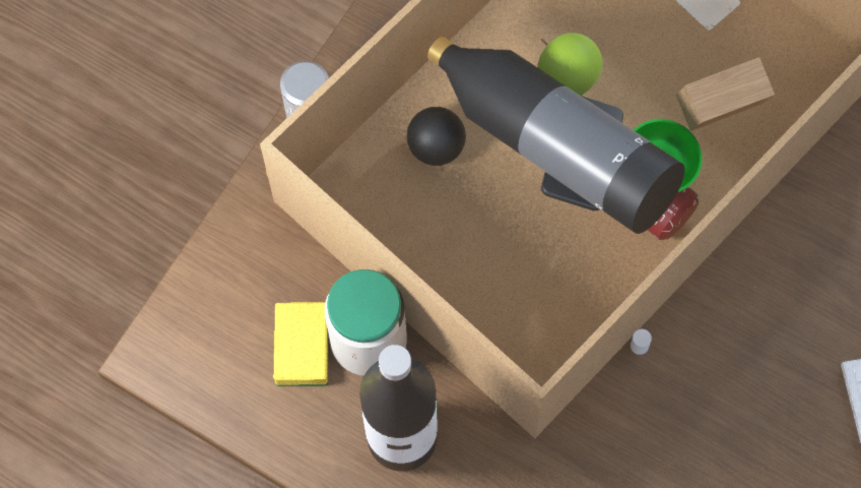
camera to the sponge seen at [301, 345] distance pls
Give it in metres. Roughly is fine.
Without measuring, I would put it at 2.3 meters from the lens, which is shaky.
Its depth is about 2.1 meters.

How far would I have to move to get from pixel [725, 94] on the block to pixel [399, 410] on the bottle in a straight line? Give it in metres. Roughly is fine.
My estimate is 0.5 meters.

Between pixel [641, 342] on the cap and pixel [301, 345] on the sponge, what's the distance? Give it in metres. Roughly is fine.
I get 0.4 meters.

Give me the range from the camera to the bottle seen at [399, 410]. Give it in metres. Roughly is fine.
I'd estimate 1.9 meters.

